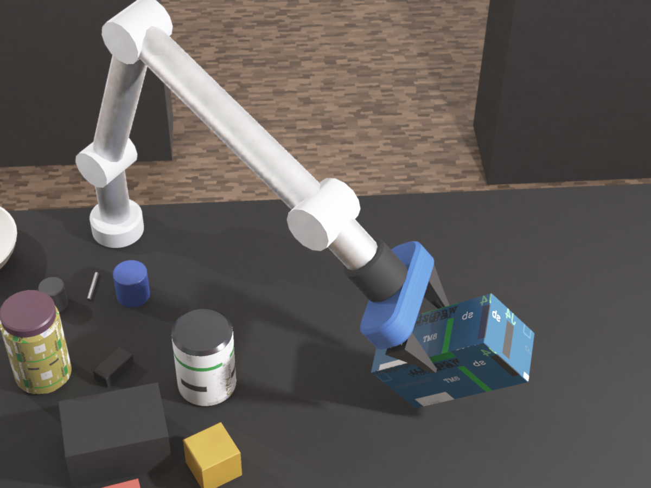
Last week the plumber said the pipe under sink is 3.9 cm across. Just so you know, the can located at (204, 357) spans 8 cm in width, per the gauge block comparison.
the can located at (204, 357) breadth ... 8 cm
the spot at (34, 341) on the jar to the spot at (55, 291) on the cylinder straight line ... 18 cm
